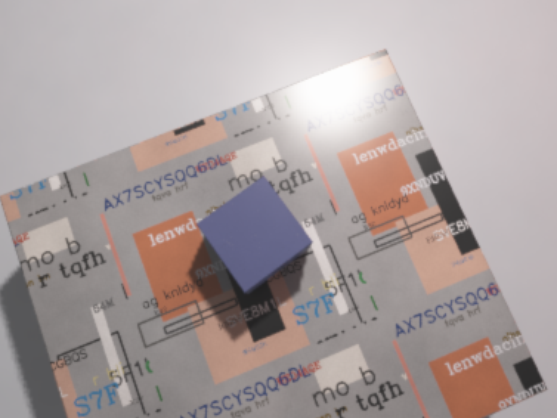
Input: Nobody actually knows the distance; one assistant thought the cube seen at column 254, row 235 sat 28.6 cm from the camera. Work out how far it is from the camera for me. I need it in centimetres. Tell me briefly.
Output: 26.2 cm or so.
